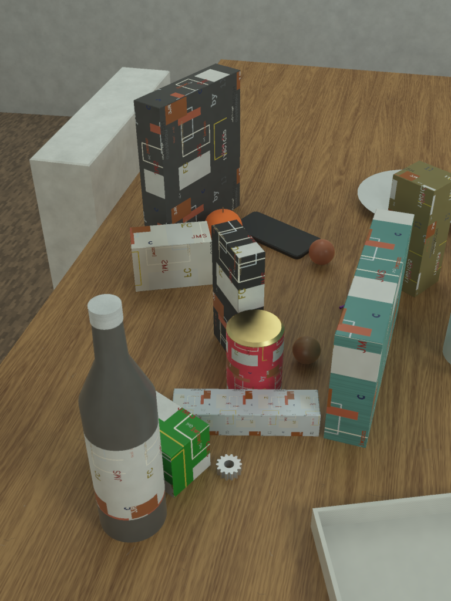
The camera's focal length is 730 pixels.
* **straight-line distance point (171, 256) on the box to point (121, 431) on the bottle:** 481 mm
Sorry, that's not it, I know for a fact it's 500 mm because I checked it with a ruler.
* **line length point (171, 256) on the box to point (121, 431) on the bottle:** 500 mm
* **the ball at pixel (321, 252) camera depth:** 1239 mm
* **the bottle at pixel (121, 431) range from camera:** 722 mm
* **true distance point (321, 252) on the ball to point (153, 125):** 348 mm
